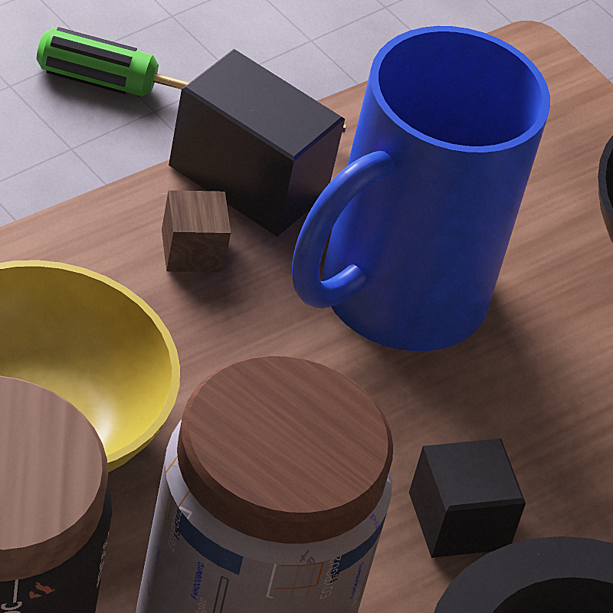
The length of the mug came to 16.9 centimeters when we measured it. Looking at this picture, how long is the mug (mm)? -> 169 millimetres
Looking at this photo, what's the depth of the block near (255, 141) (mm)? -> Approx. 1413 millimetres
